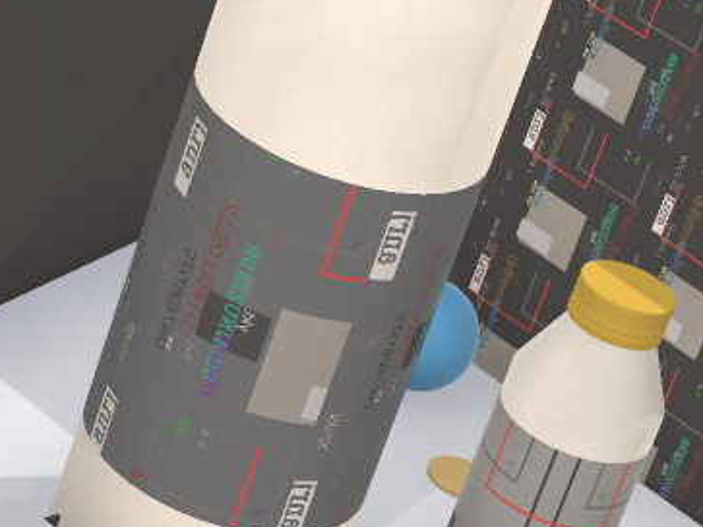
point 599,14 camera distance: 1128 mm
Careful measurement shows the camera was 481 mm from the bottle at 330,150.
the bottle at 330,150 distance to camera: 481 mm
